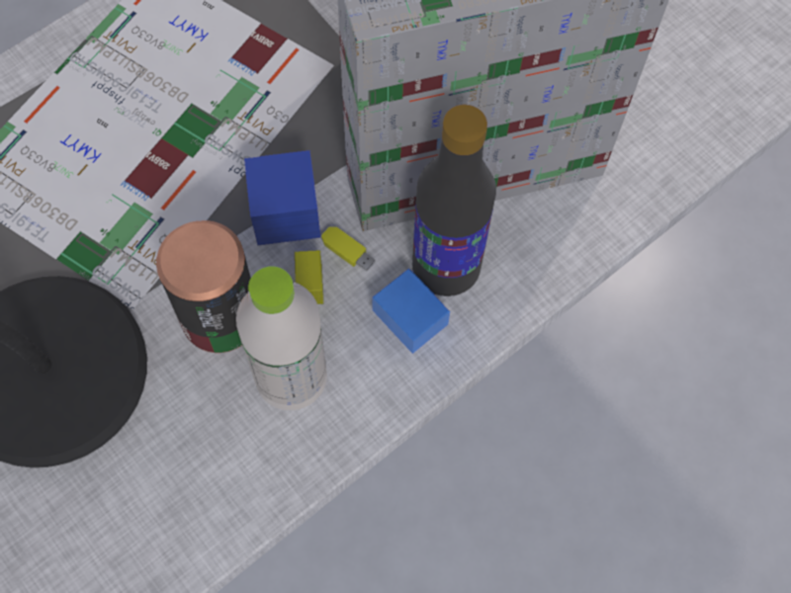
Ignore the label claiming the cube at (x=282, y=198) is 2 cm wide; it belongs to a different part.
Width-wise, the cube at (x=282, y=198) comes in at 5 cm.
